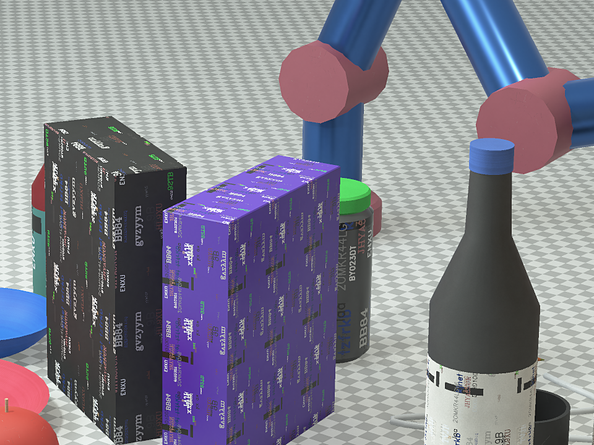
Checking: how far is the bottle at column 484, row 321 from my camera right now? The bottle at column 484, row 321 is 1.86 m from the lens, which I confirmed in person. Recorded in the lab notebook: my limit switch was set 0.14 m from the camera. 1.86 m.
